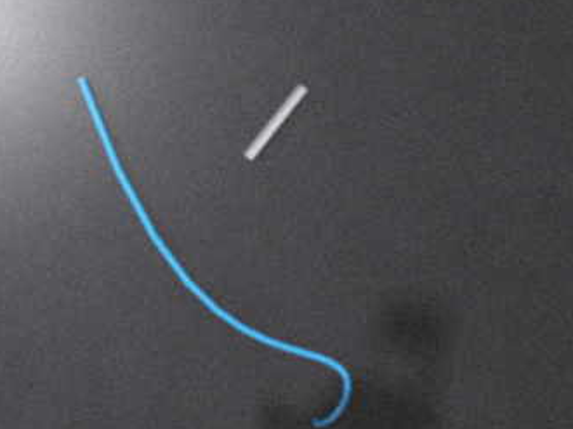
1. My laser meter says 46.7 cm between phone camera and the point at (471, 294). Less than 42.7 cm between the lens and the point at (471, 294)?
No
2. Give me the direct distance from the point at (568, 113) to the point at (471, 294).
About 17.2 cm
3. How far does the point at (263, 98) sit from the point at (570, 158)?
About 26.5 cm
